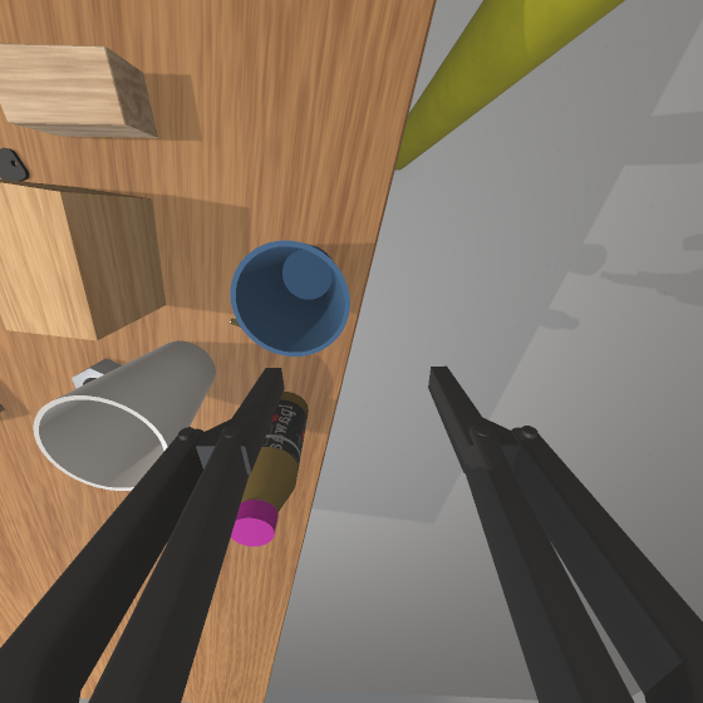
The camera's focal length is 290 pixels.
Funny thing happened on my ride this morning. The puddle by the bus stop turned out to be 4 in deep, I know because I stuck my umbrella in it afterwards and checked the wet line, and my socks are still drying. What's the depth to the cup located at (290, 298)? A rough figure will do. 10 in
